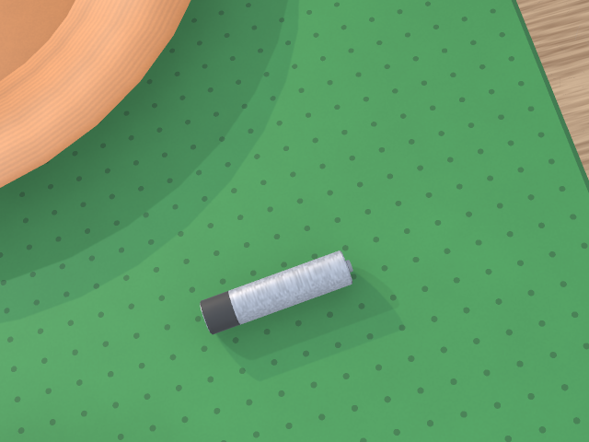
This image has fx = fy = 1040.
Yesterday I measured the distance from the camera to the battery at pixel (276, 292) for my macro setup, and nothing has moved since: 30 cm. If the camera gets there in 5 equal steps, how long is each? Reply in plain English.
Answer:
Going by the figure you gave, it's 6 cm.
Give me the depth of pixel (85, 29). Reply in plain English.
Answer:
The depth of pixel (85, 29) is 35 cm.
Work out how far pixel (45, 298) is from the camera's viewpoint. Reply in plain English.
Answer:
The distance from the camera to pixel (45, 298) is 32.1 cm.
